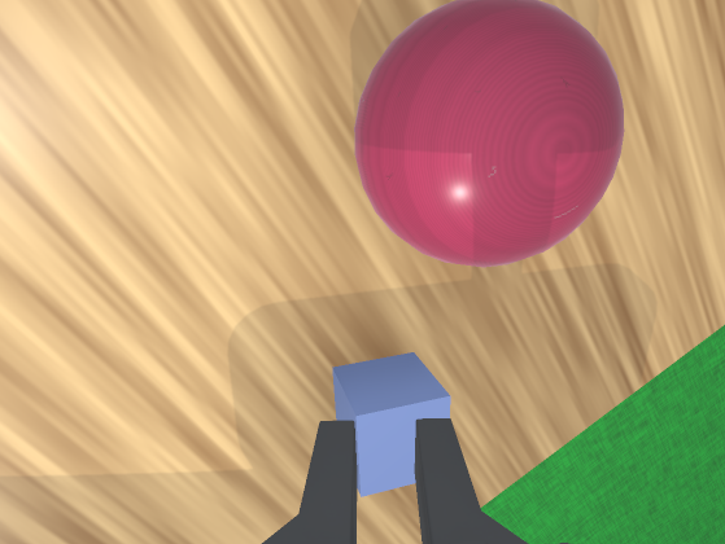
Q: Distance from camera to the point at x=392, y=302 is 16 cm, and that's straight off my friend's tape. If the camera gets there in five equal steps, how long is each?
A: 3.2 cm.
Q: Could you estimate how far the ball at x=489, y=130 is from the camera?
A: 9.1 cm.
